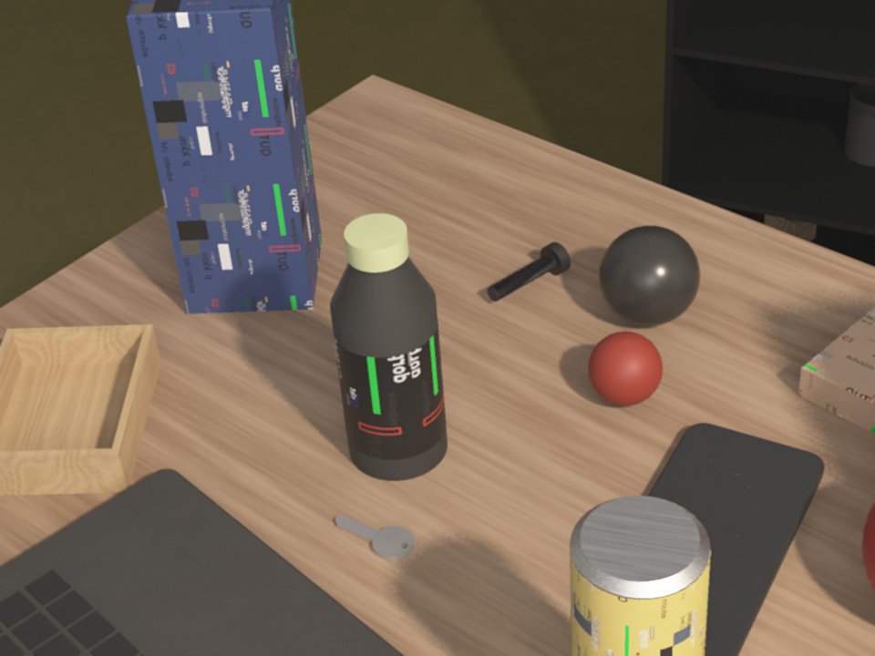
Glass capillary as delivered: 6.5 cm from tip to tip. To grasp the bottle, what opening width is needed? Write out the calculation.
Depth ≈ 80.0 cm
Endpoints: (335, 353), (438, 340)
Size in the image = √((438 - 335)² + (353 - 340)²) = 104 px
Focal length ≈ 1620 px
Actual size = depth · size in the image / focal length = 80.0 · 104 / 1620 = 5.1 cm
